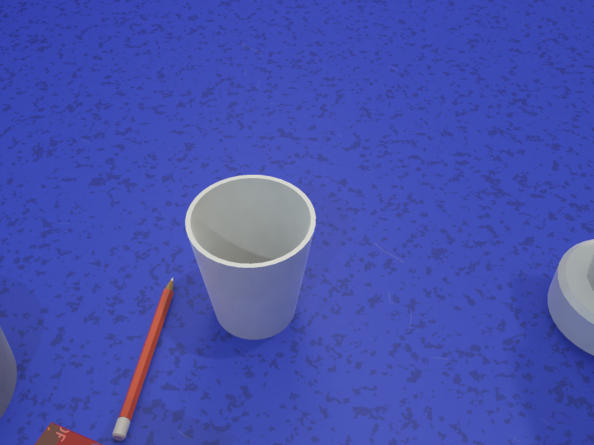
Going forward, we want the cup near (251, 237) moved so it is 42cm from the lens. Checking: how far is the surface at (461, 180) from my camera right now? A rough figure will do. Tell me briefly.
60cm, roughly.

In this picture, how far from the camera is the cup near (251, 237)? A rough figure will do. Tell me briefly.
Depth: 50cm.

